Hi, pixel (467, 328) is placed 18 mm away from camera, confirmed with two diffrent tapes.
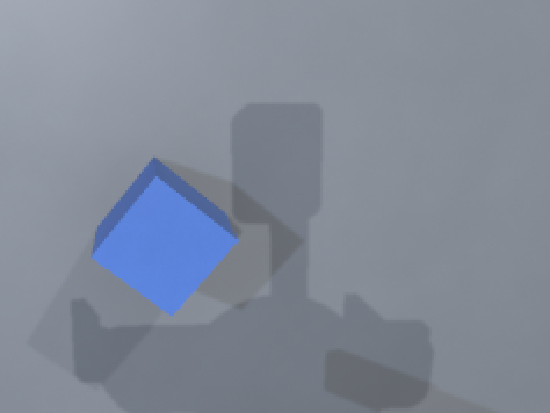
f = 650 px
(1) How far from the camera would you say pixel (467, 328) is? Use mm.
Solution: I think there's been a mix-up: it looks like 319 mm, not 18 mm.
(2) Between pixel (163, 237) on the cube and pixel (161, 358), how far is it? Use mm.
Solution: 81 mm
